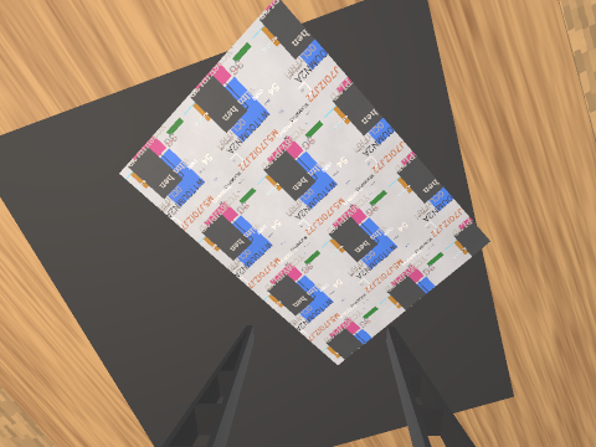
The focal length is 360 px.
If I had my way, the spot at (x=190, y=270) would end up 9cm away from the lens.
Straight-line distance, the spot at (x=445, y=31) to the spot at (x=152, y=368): 45cm.
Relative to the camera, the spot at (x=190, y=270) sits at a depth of 37cm.
